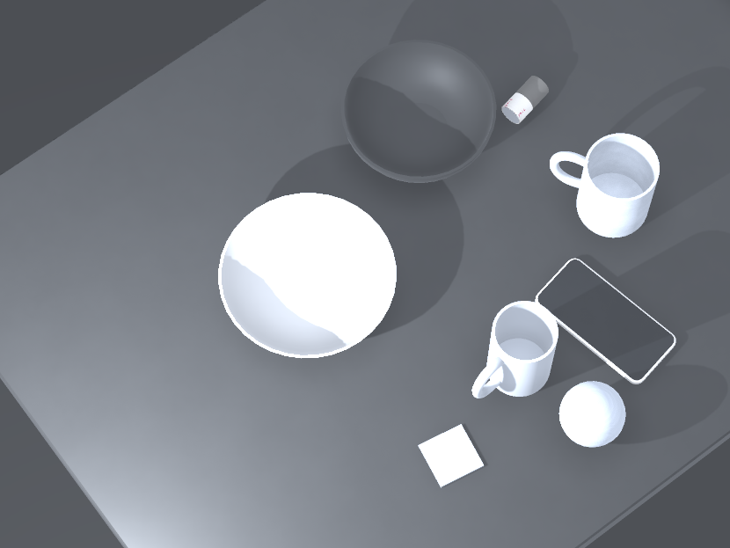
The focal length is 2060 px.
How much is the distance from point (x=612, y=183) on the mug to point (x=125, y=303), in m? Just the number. 0.53
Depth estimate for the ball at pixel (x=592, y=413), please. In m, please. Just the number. 2.05
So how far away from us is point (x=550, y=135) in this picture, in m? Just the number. 2.24
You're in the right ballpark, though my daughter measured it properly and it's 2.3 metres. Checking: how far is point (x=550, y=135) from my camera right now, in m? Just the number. 2.3
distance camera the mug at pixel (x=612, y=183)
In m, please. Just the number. 2.27
